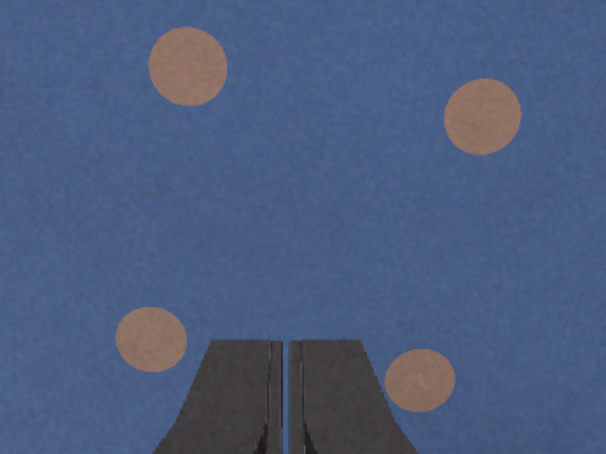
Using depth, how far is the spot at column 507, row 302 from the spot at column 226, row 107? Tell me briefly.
About 68 mm apart.
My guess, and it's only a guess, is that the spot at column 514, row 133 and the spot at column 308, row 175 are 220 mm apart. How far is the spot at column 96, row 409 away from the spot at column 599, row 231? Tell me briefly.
About 108 mm, straight-line.
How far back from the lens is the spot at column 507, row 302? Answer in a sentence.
It's 136 mm away.
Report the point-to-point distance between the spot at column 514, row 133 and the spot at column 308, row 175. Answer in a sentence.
My estimate is 40 mm.
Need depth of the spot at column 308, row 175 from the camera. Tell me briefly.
About 127 mm.
